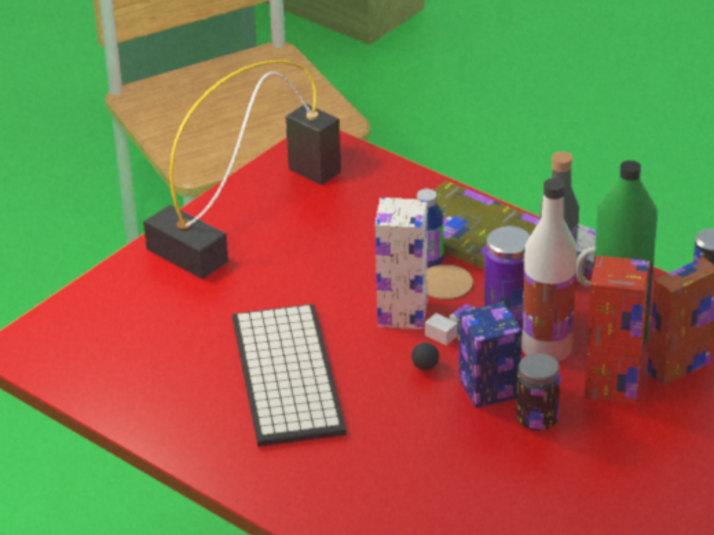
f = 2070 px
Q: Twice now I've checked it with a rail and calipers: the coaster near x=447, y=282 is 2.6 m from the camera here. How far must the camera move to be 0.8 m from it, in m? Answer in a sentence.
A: It works out to 1.8 m.
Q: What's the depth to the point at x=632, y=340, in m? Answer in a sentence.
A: The range from the camera to the point at x=632, y=340 is 2.36 m.
